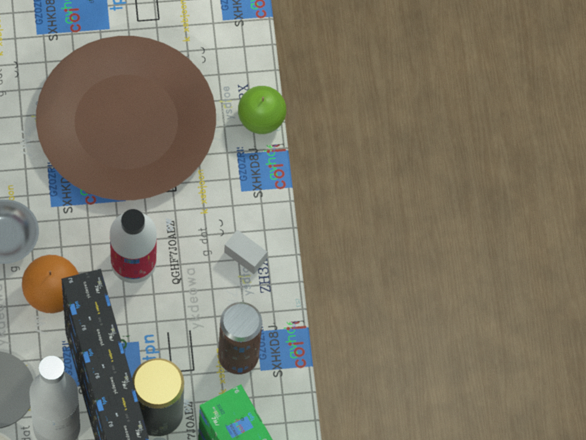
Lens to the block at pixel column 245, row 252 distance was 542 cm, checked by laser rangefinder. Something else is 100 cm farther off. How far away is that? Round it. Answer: 642 cm.
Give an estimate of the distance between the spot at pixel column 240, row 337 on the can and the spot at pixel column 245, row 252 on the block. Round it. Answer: 26 cm.
